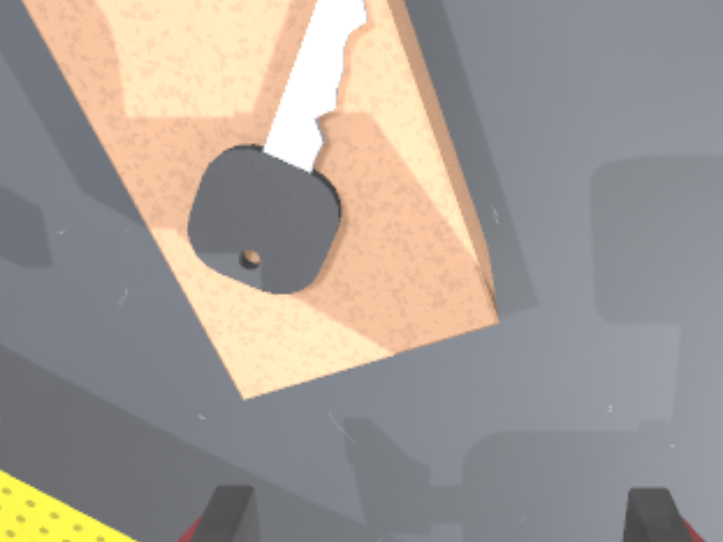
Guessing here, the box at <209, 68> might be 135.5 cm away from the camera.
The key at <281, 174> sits 11.8 cm from the camera.
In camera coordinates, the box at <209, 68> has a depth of 11.6 cm.
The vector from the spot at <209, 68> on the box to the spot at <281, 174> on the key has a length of 2.1 cm.
